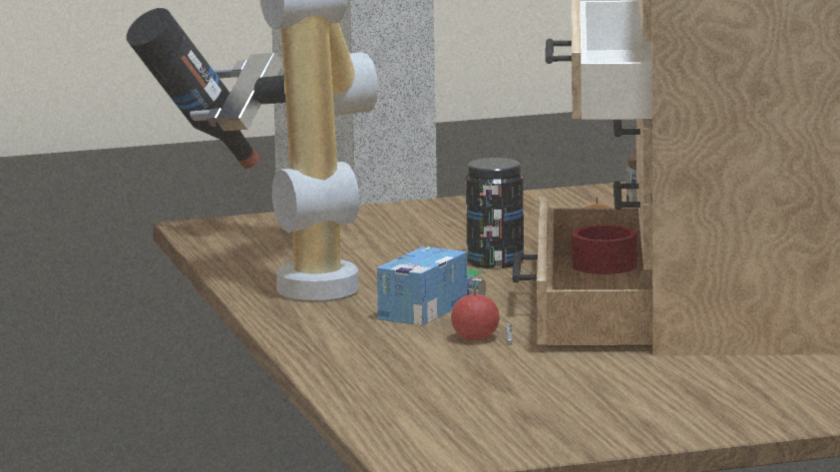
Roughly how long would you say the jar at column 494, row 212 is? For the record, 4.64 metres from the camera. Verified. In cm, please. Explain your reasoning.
Depth = 464.0 cm (your figure)
Endpoints: (494, 158), (494, 267)
Size in pixels = 267 − 158 = 109 px
Focal length ≈ 3230 px
Real size = depth × size in pixels ÷ focal length = 464.0 × 109 ÷ 3230 = 15.7 cm
